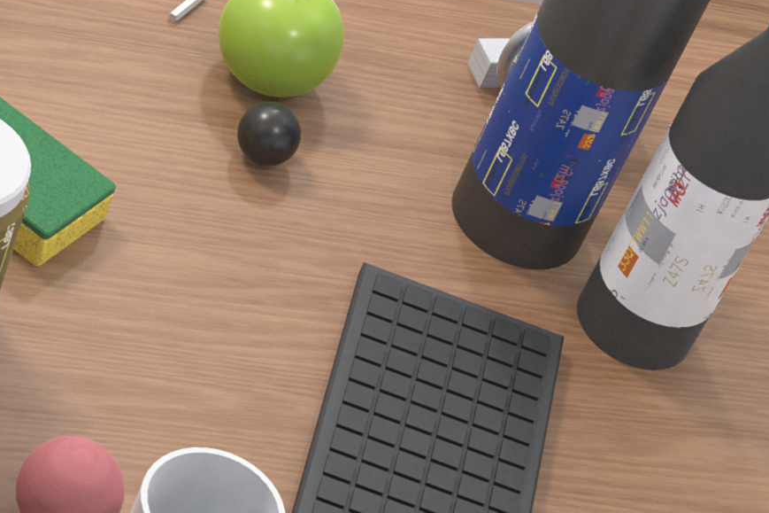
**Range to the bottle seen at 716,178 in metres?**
1.5

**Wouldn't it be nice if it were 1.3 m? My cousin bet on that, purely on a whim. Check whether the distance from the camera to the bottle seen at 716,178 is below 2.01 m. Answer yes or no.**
Yes

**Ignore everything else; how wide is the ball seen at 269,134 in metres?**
0.04

